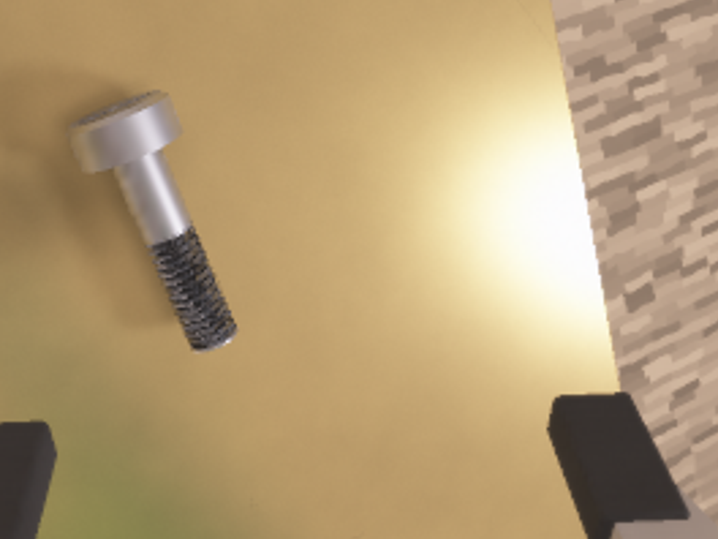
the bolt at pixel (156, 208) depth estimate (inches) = 8.7
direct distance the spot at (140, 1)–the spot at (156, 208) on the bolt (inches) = 2.4
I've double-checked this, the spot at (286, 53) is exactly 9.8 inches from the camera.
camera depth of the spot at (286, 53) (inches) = 9.8
